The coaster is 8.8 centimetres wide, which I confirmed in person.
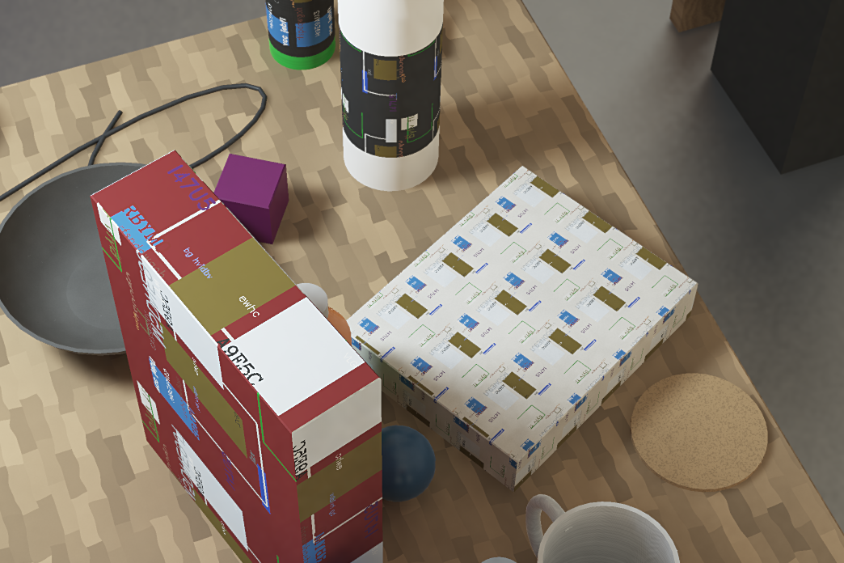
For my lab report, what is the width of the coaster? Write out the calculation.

Physical size = 8.8 cm, as given
So the width is 8.8 cm.
